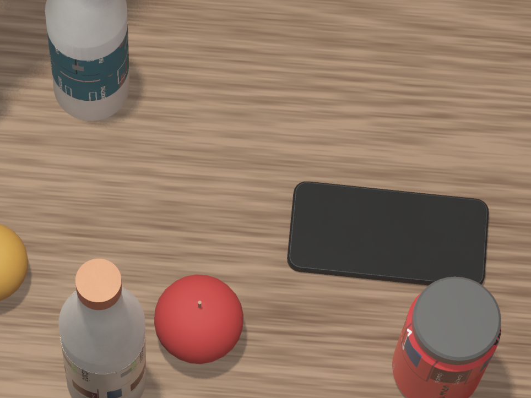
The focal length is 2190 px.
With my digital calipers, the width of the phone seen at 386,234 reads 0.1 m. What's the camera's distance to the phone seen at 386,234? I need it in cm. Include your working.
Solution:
True span ~ 10.0 cm (from the question)
Edges: (384, 280), (393, 190)
Apparent span = sqrt((393 - 384)**2 + (280 - 190)**2) = 90 px
Depth = focal length * true span / apparent span = 2190 * 10.0 / 90 = 243.3 cm
